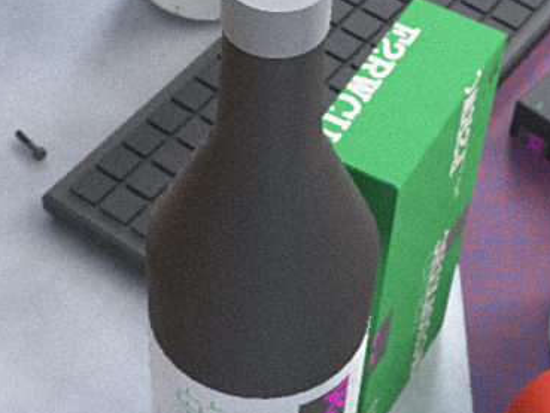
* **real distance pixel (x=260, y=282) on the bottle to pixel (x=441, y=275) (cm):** 19.8
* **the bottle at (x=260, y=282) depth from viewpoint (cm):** 45.7
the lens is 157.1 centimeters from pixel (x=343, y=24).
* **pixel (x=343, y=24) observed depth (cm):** 157.1
